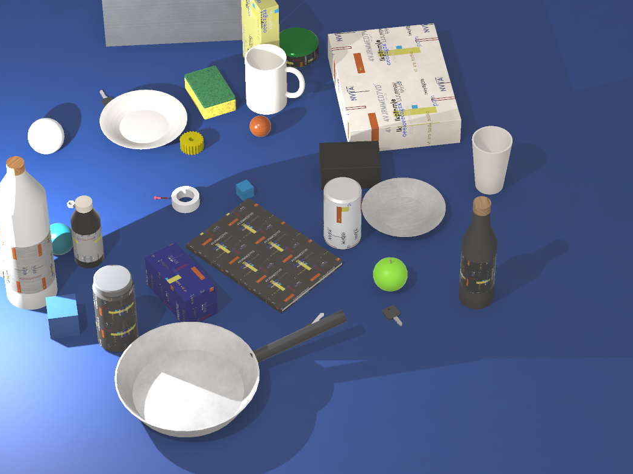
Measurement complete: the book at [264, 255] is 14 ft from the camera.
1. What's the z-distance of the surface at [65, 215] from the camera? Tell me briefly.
That's 14.3 ft.
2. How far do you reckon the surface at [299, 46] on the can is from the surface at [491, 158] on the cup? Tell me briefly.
It comes to 1.7 ft.
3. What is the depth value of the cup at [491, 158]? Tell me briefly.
The depth is 14.1 ft.
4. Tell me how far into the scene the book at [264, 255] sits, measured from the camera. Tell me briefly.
No need to estimate: it's 14 ft.
